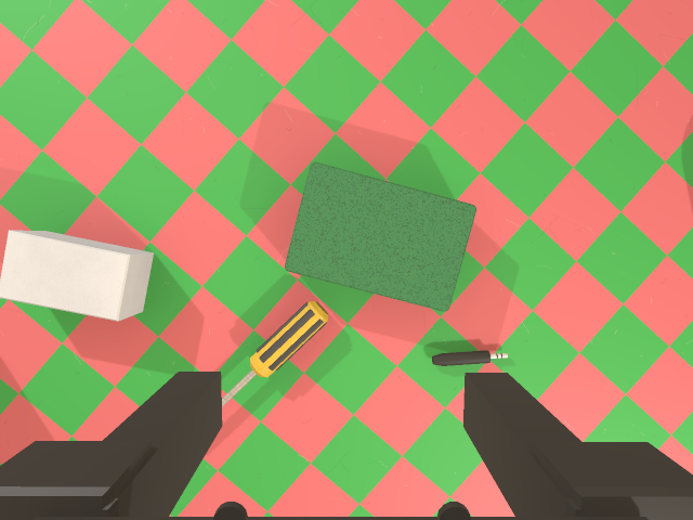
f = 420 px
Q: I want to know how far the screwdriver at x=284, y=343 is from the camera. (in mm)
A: 287
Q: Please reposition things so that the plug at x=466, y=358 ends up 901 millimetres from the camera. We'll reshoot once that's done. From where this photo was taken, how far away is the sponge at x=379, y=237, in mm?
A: 272
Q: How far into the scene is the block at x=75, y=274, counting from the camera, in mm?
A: 263
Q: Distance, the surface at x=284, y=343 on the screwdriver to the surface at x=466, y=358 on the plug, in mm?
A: 131
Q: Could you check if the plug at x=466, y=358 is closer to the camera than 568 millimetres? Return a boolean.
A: True
